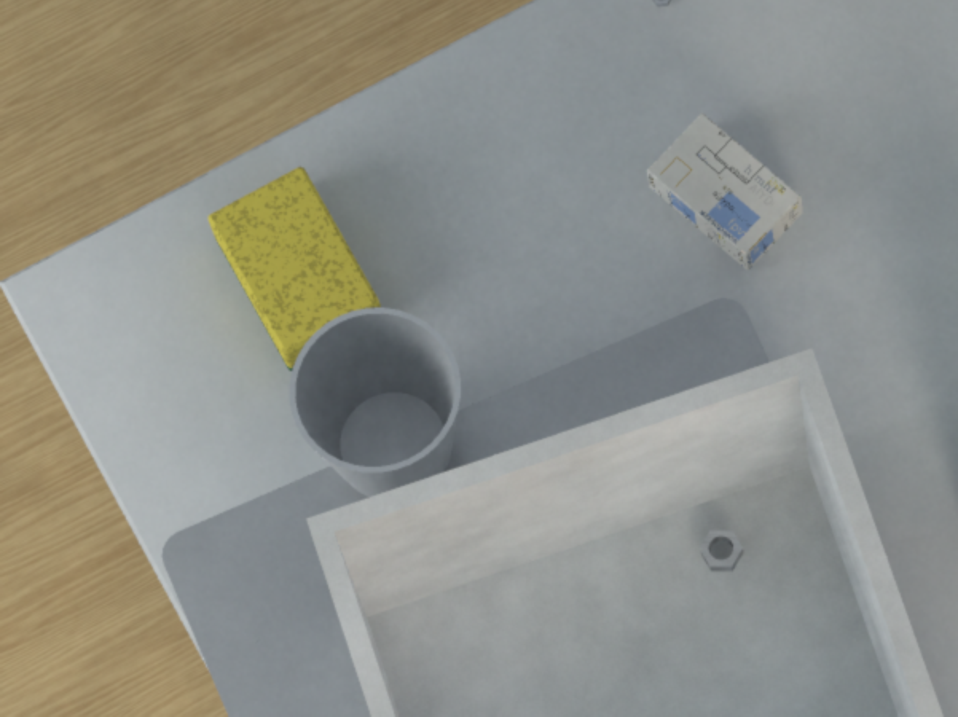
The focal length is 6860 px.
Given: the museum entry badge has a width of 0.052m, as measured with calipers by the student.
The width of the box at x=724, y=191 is 0.05m.
